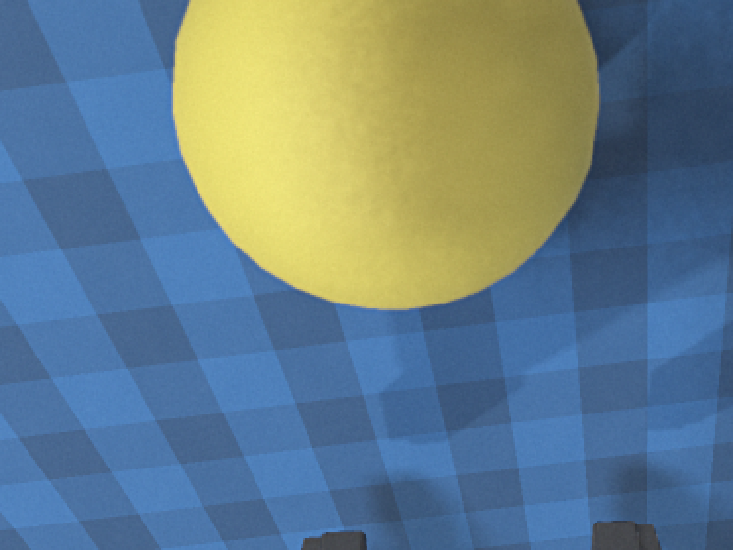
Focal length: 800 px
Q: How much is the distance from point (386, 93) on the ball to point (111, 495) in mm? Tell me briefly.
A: Around 116 mm, point to point.
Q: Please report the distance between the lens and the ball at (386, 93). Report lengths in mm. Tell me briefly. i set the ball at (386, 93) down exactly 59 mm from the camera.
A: The depth is 59 mm.
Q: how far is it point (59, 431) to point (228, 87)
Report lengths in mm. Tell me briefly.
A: It comes to 96 mm.
